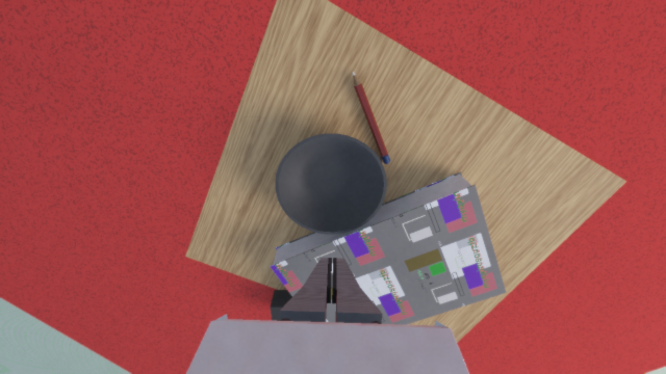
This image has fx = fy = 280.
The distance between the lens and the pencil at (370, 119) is 26.5 centimeters.
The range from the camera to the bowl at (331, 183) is 29.6 centimeters.
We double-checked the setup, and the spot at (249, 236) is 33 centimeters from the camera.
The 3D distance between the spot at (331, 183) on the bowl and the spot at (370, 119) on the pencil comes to 7.8 centimeters.
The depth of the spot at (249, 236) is 33 centimeters.
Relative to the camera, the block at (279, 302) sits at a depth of 34.7 centimeters.
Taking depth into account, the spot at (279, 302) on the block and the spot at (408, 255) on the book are 17.1 centimeters apart.
